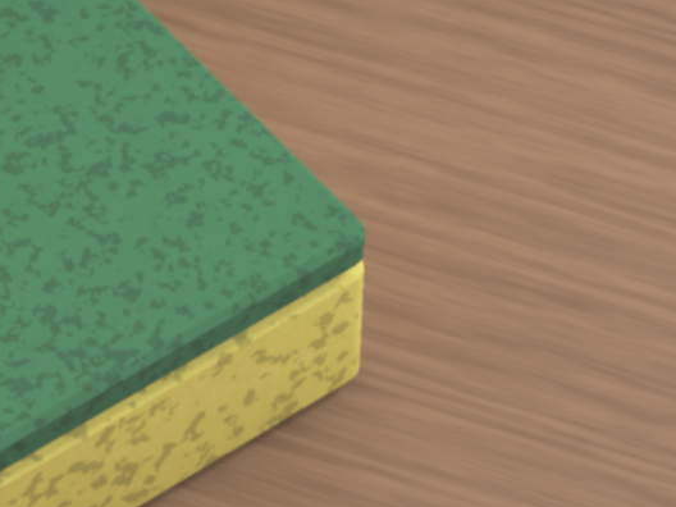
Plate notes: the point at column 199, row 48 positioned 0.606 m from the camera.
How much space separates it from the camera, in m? 0.606 m
